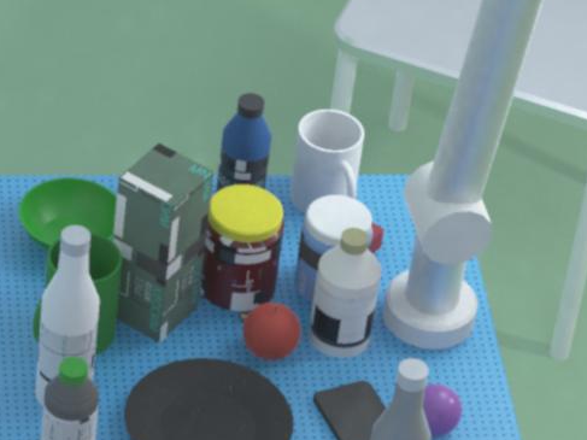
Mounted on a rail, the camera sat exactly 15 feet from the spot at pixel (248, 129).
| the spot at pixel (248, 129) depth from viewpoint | 15 feet. |
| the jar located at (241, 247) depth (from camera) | 14.6 feet. |
